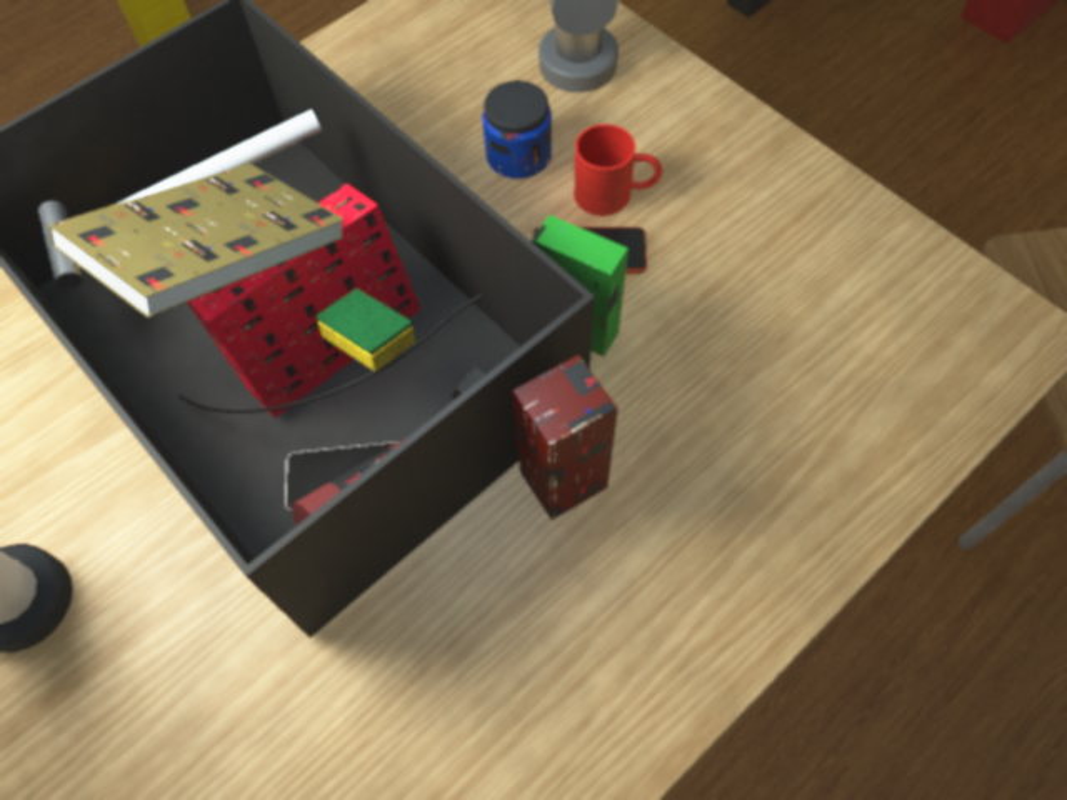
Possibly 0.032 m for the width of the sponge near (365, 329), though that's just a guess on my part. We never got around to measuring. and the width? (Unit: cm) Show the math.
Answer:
Distance ≈ 91.6 cm
Edges: (349, 354), (382, 304)
Size in the image = √((382 − 349)² + (354 − 304)²) = 60 px
Focal length ≈ 910 px
Actual size = distance × size in the image / focal length = 91.6 × 60 / 910 = 6.0 cm
